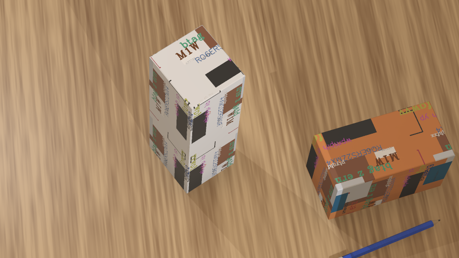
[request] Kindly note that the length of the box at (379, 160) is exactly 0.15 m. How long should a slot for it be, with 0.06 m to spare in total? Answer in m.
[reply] 0.21 m
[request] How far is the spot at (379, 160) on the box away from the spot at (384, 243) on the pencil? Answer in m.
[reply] approx. 0.1 m
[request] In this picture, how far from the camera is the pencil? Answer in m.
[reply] approx. 1.37 m
